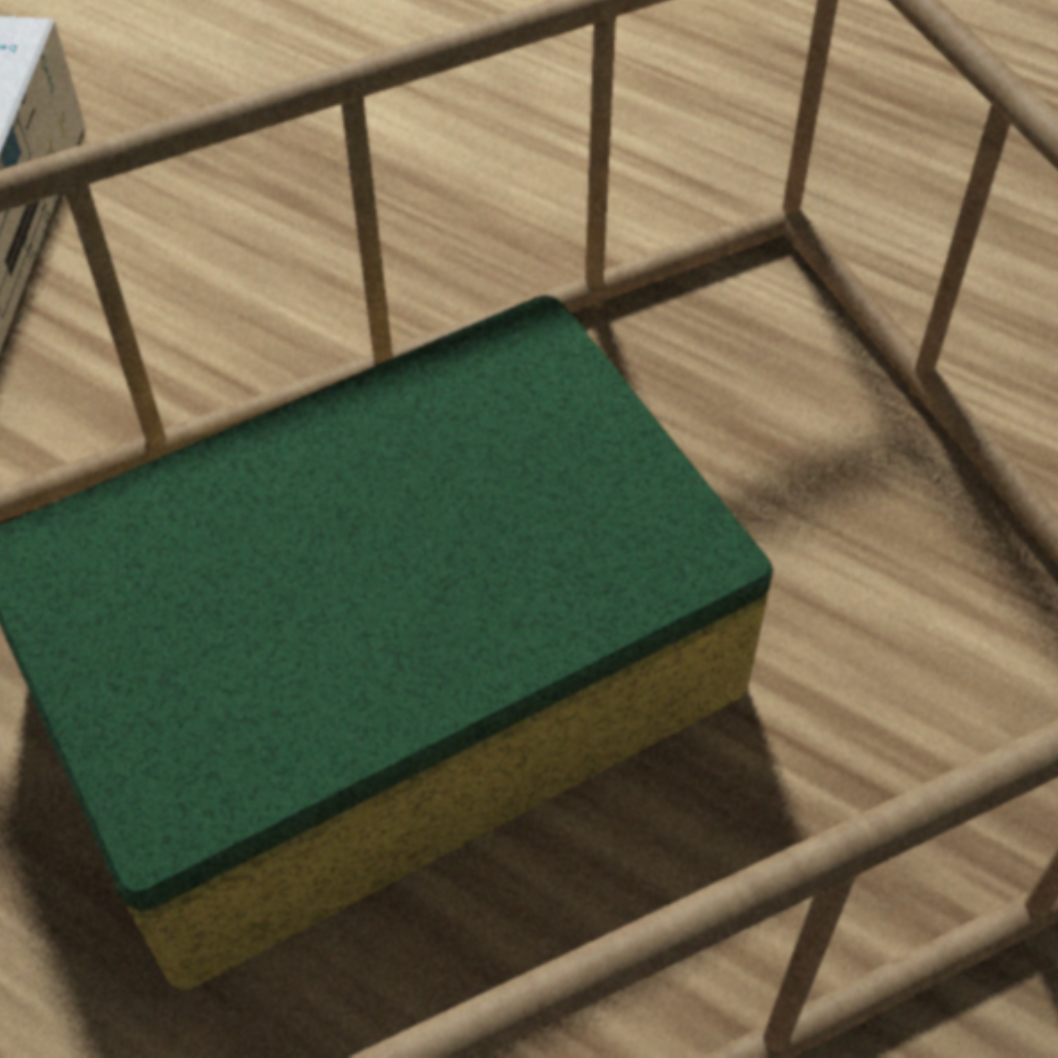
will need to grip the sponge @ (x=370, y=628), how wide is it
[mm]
109
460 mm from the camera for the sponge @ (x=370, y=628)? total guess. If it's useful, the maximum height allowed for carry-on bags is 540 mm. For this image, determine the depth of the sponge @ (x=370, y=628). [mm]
245
